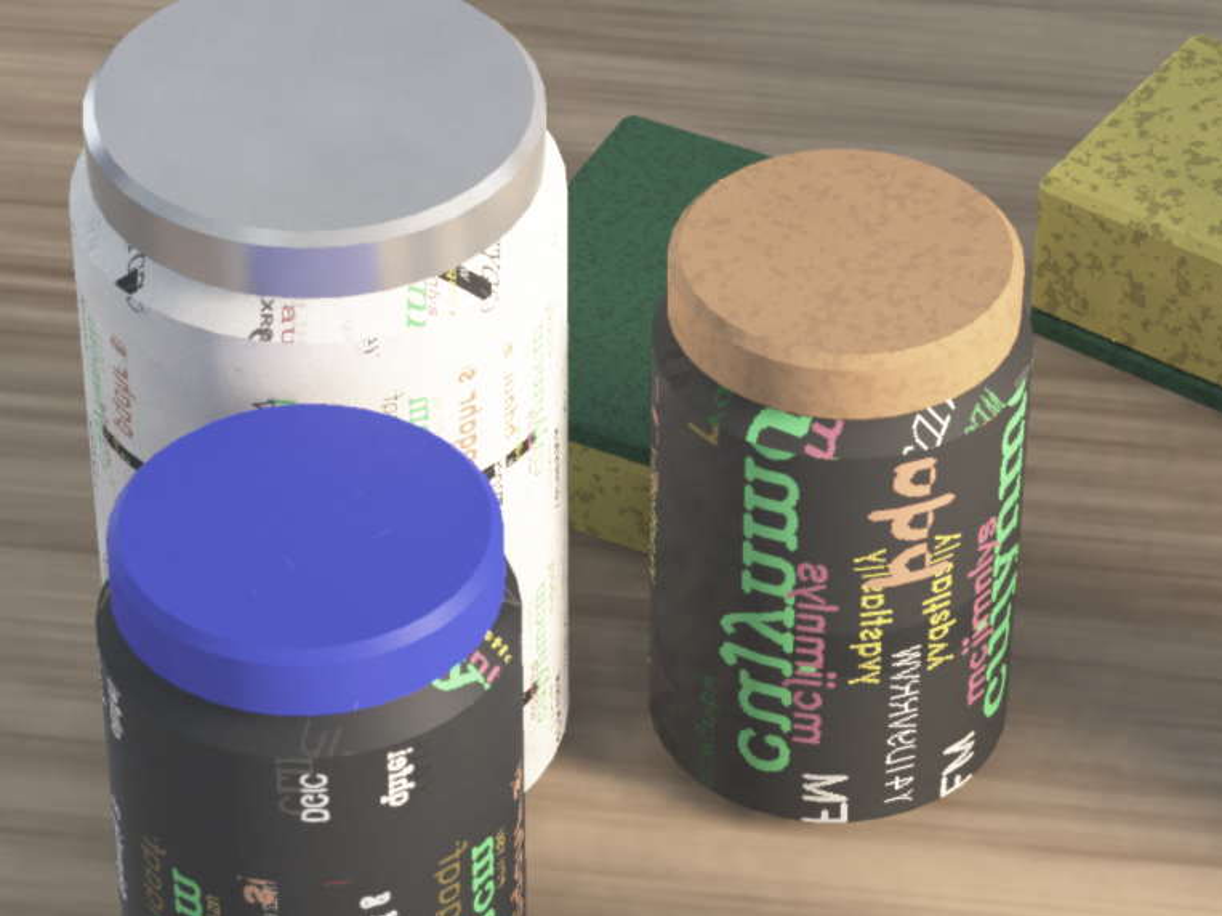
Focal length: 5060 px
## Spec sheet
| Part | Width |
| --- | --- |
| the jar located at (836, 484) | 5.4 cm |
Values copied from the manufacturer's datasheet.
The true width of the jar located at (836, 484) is 5.4 cm.
